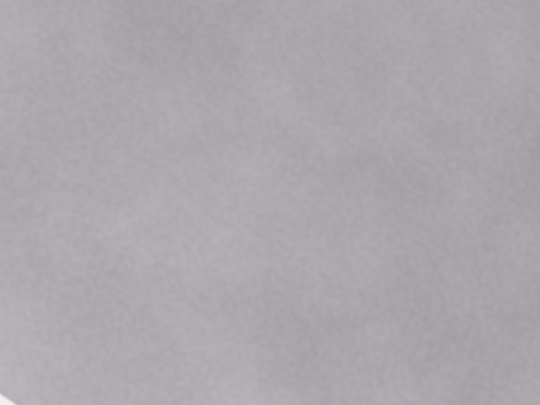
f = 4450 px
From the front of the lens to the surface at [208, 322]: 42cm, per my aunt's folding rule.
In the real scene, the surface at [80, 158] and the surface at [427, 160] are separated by 3.7cm, point to point.
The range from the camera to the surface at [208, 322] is 42cm.
